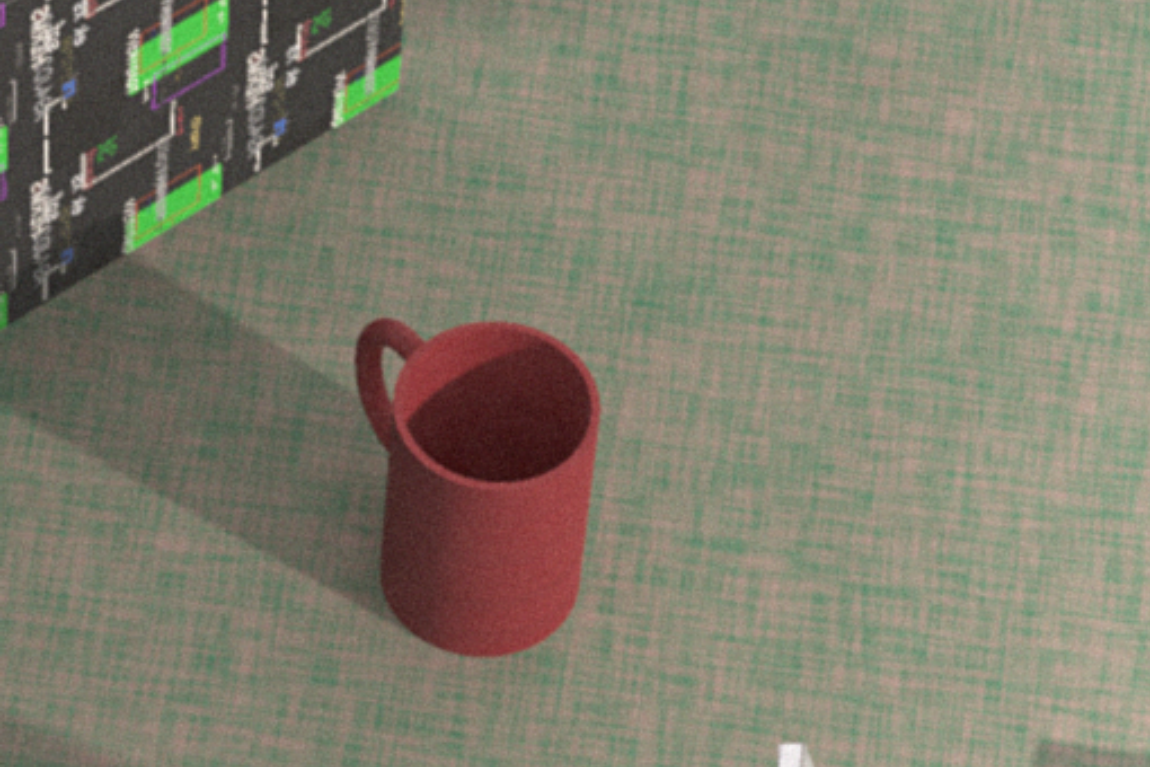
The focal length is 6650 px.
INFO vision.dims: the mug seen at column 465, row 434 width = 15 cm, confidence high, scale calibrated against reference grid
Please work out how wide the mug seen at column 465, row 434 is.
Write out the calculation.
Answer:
Physical size ≈ 15.0 cm, as given
There's nothing to calculate: the width is 15.0 cm.
